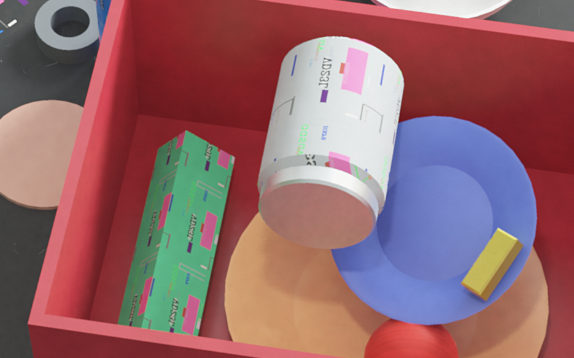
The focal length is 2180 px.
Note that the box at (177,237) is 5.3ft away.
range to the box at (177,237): 5.3ft
